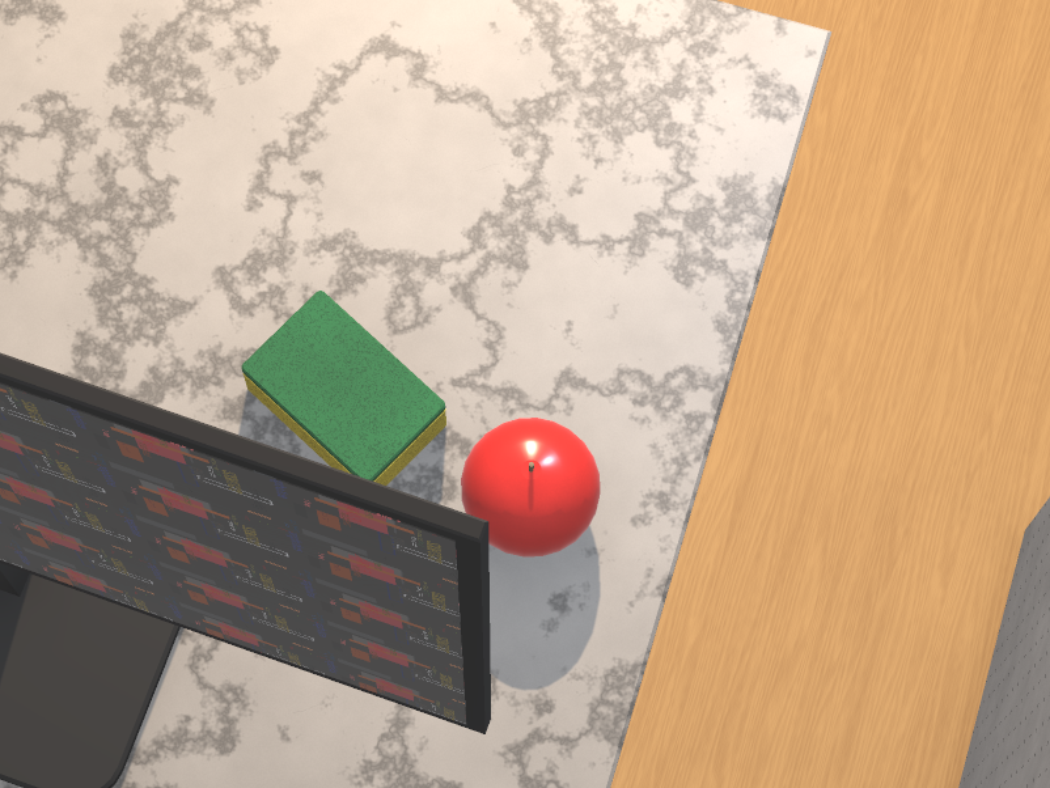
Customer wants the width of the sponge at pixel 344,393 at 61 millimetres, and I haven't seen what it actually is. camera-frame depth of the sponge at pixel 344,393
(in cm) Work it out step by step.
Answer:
Real span ≈ 6.4 cm
Edges: (303, 439), (386, 350)
Span in the image = sqrt((386 - 303)^2 + (439 - 350)^2) = 122 px
Focal length ≈ 2710 px
Depth = focal length * real span / span in the image = 2710 * 6.4 / 122 = 142.2 cm
